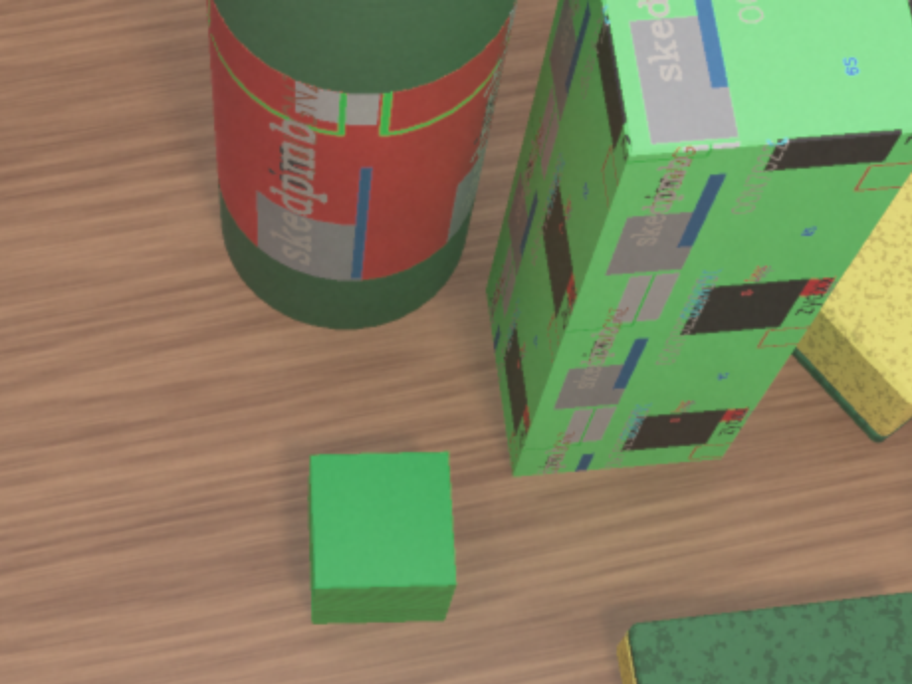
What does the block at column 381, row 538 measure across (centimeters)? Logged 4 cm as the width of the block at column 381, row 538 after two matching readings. 4 cm
